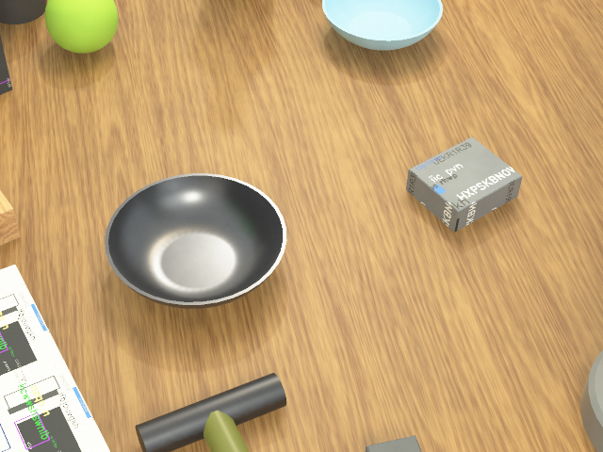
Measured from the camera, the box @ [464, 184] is 92.6 centimeters away.
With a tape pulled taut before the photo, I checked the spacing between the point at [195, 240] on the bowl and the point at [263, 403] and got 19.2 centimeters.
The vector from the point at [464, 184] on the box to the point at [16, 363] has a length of 48.4 centimeters.
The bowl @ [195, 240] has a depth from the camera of 90.5 centimeters.
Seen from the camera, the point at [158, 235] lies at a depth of 90.6 centimeters.
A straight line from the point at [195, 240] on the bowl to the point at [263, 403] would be 19.2 centimeters long.
